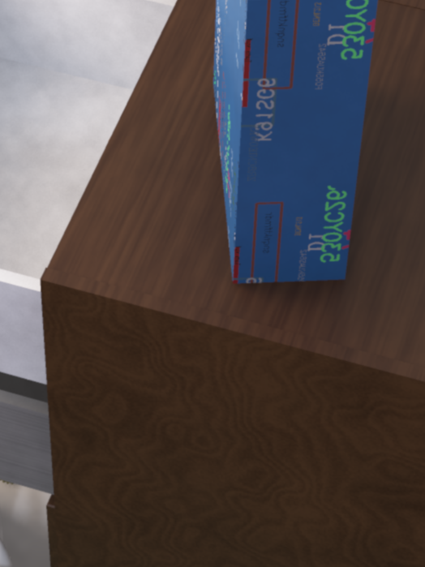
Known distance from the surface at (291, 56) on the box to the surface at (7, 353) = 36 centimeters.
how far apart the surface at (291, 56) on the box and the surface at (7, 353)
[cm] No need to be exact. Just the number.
36

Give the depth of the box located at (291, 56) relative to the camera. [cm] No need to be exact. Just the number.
112

